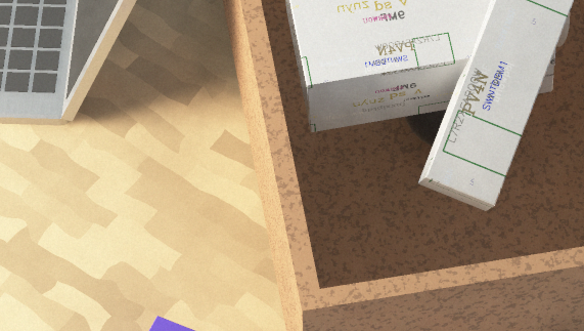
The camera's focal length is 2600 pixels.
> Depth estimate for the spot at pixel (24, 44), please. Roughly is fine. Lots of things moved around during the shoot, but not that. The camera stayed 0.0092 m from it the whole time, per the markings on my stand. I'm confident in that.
0.0092 m can't be right. It looks like about 1.8 m.
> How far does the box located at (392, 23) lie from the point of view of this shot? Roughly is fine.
1.6 m
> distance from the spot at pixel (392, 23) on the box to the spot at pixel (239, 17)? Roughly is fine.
0.1 m
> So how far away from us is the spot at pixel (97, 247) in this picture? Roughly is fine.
1.7 m
